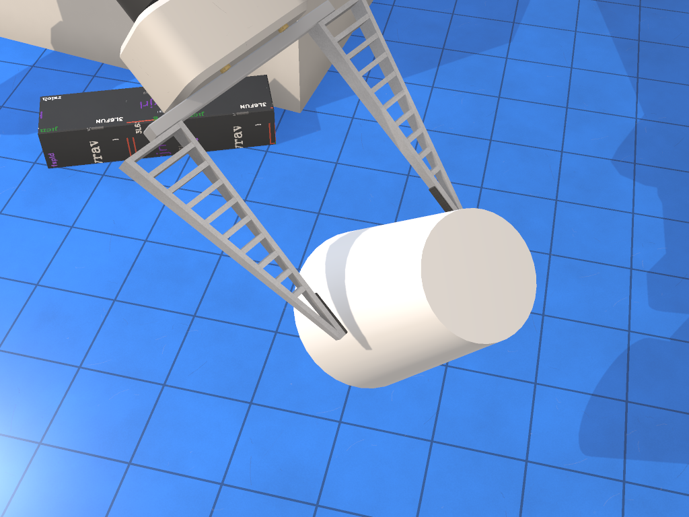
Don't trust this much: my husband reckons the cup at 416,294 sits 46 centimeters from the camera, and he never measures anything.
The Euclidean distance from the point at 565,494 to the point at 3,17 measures 64.2 centimeters.
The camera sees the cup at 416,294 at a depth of 36.3 centimeters.
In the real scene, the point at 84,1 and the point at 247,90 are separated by 17.2 centimeters, point to point.
